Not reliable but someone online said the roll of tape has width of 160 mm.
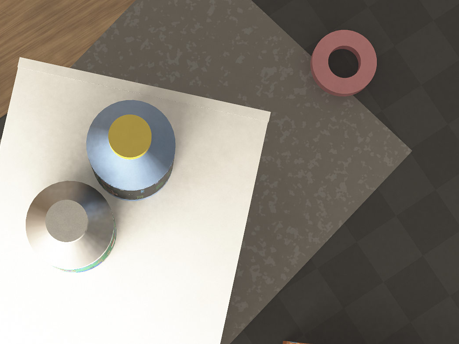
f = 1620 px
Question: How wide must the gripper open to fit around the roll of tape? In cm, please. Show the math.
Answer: Distance: about 158.1 cm
Endpoints: (316, 46), (371, 79)
Span in the image = sqrt((371 - 316)^2 + (79 - 46)^2) = 64 px
Actual span = distance * span in the image / focal length = 158.1 * 64 / 1620 = 6.2 cm
